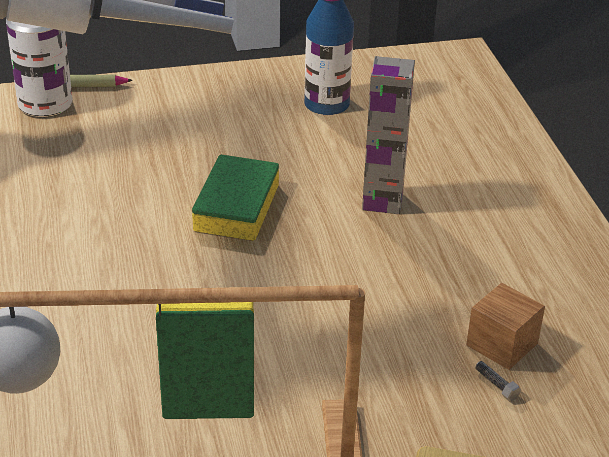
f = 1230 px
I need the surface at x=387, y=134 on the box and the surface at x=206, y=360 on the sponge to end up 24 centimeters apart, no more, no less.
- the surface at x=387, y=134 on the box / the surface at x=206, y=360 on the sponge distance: 42 centimeters
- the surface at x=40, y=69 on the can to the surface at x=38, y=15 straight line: 51 centimeters
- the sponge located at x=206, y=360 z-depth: 96 centimeters
